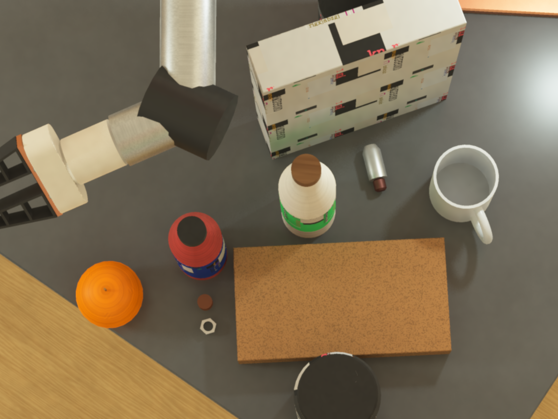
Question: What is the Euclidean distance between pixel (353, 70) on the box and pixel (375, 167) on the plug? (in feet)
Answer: 0.8 feet

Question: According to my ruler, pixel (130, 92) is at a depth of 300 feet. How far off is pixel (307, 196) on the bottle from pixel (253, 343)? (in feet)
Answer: 0.7 feet

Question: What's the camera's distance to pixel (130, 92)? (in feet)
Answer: That 300 feet doesn't fit this picture. I'd estimate 6.6 feet.

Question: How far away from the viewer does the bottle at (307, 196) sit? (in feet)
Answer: 6 feet

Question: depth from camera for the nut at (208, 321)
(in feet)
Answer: 6.4 feet

